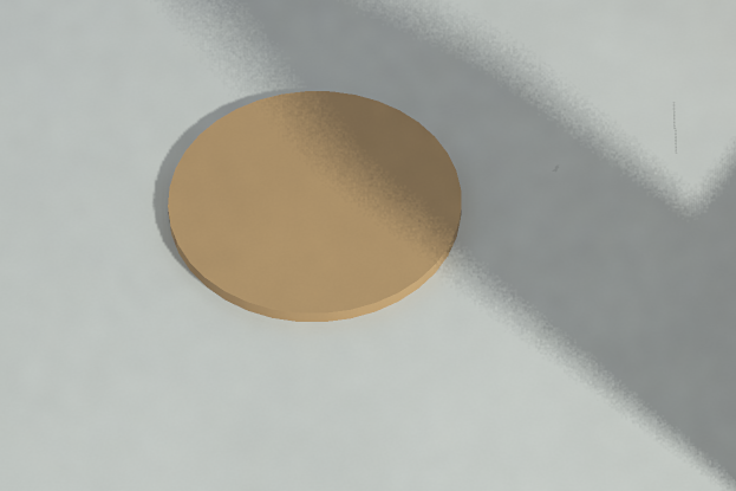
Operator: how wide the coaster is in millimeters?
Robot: For the coaster, the width is 85 mm.
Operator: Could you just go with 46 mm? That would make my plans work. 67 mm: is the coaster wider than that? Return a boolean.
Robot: True
